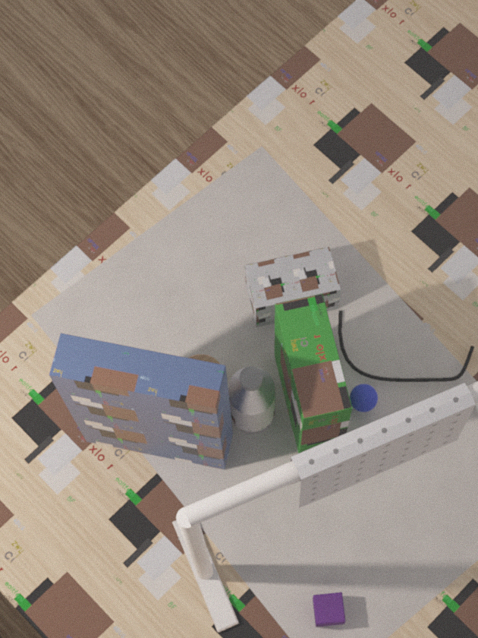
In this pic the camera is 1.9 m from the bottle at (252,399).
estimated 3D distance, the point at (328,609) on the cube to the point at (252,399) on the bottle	0.4 m
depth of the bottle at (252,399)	1.9 m
